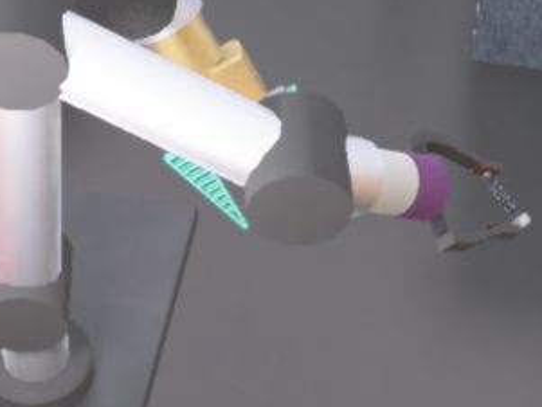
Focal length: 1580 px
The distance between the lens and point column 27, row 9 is 1.31 m.
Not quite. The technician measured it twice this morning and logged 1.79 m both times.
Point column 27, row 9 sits 1.79 m from the camera.
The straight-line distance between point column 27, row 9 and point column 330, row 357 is 2.12 m.
